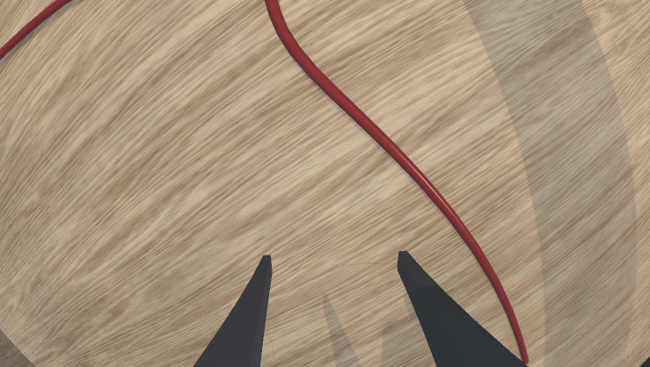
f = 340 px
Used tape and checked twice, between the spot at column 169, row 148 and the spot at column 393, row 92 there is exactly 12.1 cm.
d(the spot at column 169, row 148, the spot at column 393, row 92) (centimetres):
12.1
